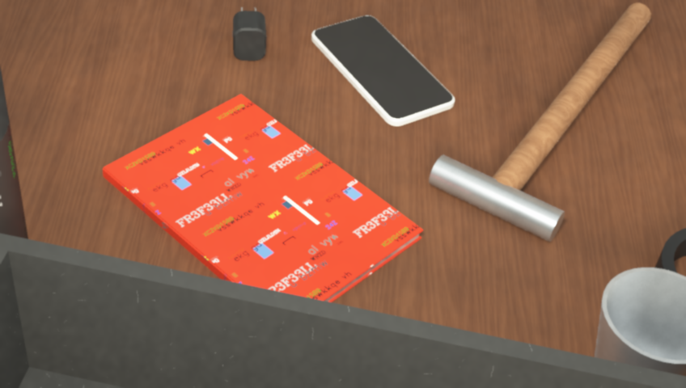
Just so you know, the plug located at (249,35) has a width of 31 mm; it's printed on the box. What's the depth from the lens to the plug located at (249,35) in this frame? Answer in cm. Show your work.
True span = 3.1 cm (your figure)
Opposite edges: (233, 33), (265, 33)
Span in the image = 265 − 233 = 32 px
Focal length ≈ 1110 px
Depth = focal length × true span ÷ span in the image = 1110 × 3.1 ÷ 32 = 107.5 cm
